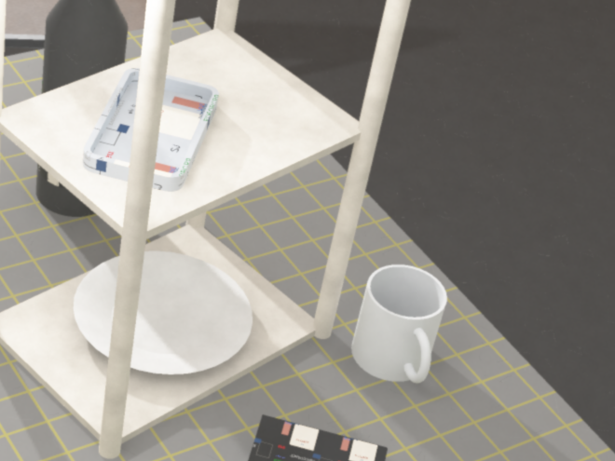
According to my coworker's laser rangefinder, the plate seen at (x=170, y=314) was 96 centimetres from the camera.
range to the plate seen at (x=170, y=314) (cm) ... 96
